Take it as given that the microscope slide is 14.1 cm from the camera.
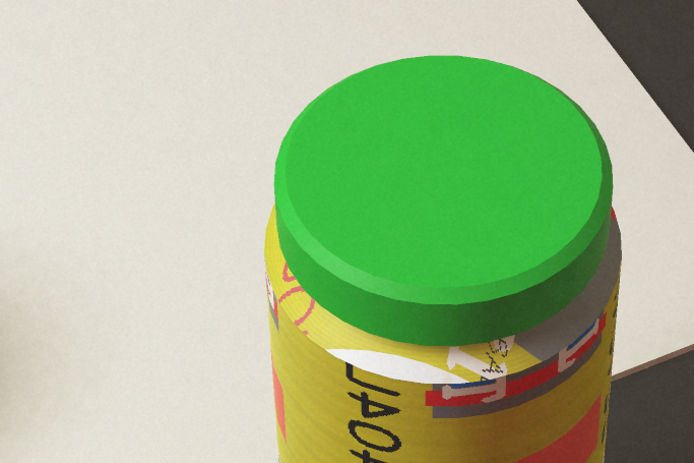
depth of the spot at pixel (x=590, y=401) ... 46.5 cm
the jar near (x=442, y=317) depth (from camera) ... 42.9 cm
